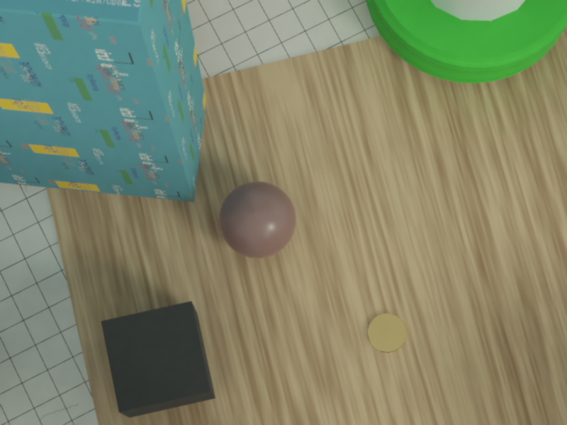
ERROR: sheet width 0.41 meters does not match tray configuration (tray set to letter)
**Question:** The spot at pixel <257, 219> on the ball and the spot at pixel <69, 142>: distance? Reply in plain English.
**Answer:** It's about 0.109 meters.

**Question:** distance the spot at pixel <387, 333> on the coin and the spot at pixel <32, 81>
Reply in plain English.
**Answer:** That's roughly 0.258 meters.

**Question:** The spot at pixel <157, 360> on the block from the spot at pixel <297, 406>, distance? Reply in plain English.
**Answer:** I'd say 0.084 meters.

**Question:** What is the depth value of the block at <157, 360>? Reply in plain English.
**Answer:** The camera is 0.657 meters from the block at <157, 360>.

